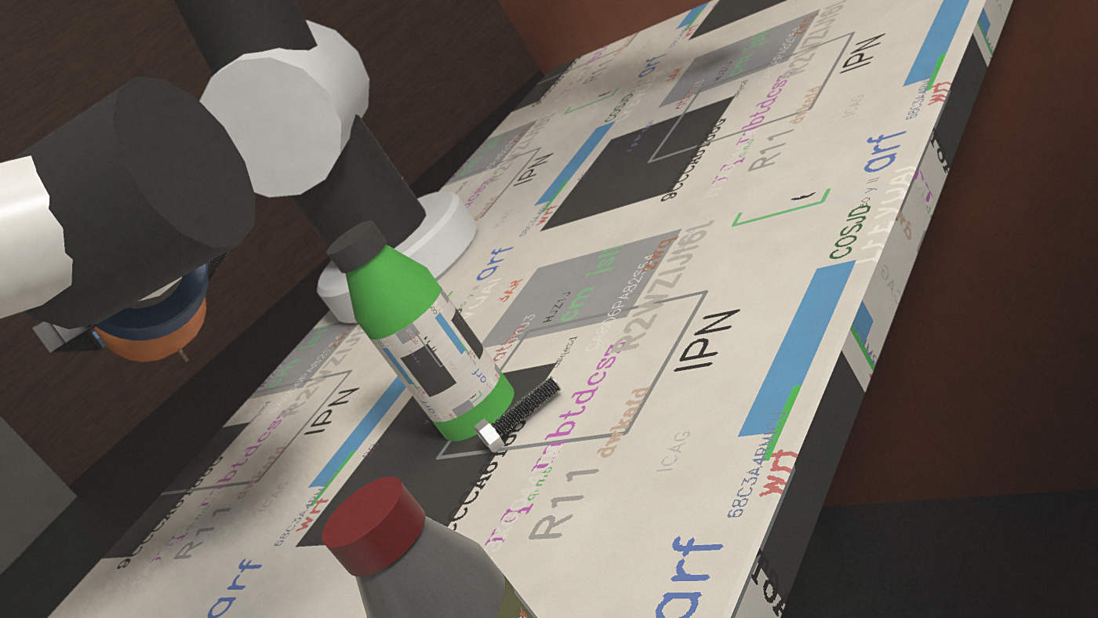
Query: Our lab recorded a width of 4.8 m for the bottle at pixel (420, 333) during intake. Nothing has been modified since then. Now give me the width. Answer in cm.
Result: Roughly 4.8 centimetres. The 4.8 m figure must have the wrong number or unit.
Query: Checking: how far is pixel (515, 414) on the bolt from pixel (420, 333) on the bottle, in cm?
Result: approx. 6.7 centimetres
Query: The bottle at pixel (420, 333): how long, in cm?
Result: approx. 13 centimetres
